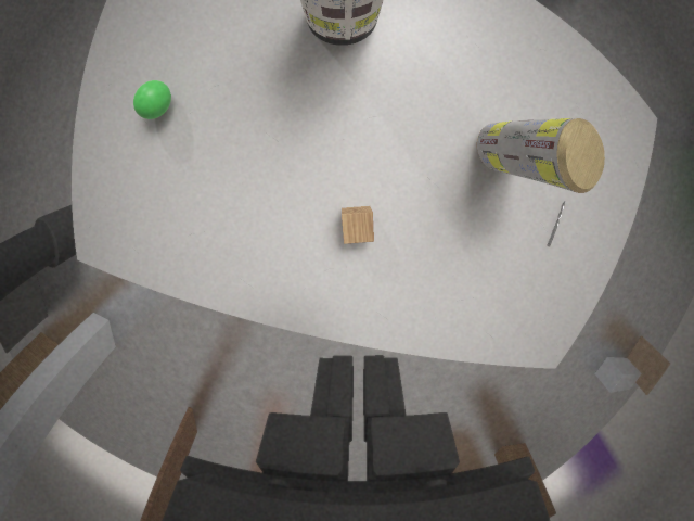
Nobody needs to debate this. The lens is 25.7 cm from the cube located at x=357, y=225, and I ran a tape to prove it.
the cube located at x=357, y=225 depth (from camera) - 25.7 cm
